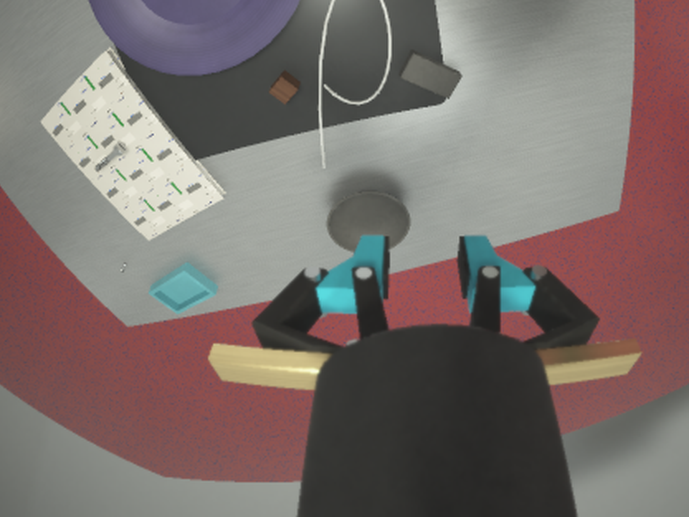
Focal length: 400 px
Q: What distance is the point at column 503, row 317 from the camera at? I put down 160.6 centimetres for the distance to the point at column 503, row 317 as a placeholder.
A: About 179.2 centimetres.
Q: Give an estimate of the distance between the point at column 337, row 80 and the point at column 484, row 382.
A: About 35.1 centimetres.
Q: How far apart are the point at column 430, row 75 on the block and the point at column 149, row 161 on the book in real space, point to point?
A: About 32.3 centimetres.
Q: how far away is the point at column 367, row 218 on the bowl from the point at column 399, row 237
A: About 4.5 centimetres.
